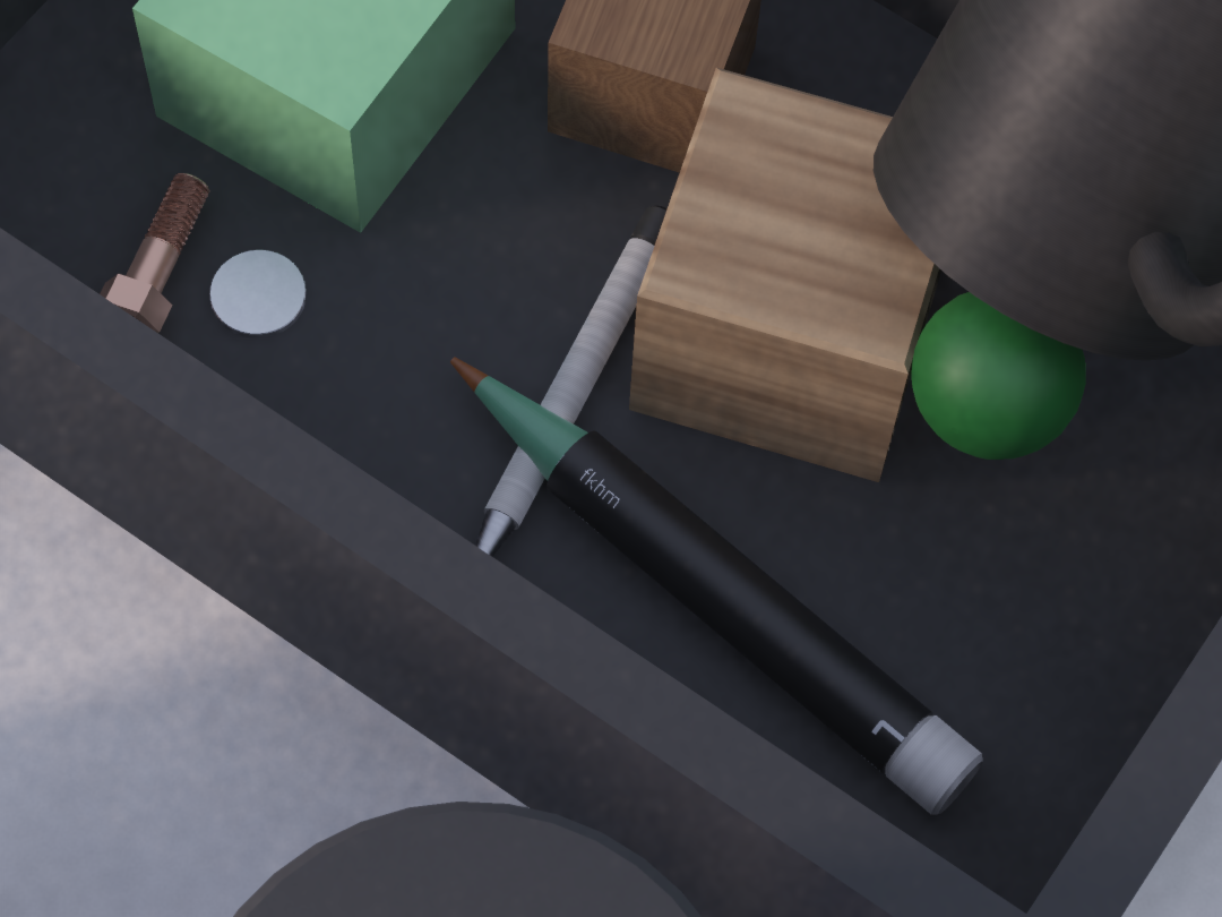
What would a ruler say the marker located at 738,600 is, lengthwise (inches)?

roughly 5.2 in

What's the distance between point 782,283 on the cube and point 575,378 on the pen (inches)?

roughly 2.3 in

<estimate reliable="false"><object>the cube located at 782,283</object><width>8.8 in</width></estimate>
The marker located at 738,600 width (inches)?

roughly 0.6 in

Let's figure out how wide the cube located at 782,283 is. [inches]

roughly 2 in

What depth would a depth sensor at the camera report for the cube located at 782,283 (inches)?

roughly 21.4 in

